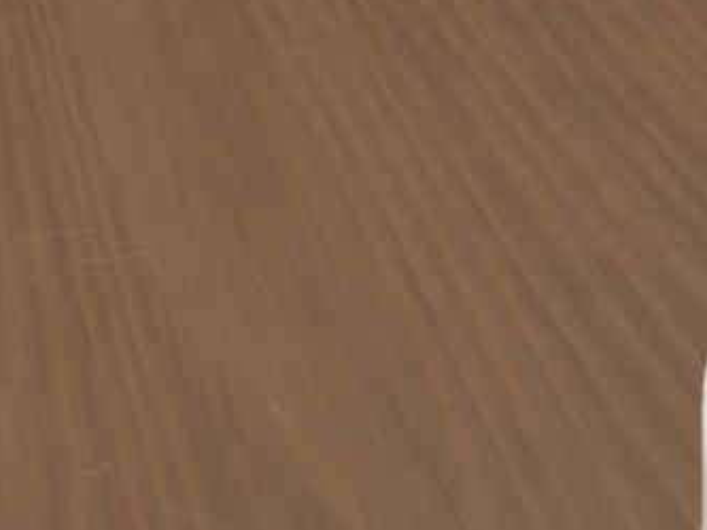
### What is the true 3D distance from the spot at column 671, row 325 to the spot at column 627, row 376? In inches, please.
Roughly 0.8 in in a straight line.

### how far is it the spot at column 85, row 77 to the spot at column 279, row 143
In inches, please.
Roughly 3 in in a straight line.

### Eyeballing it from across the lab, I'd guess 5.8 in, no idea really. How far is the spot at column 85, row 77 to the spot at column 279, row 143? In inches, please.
About 3 in.

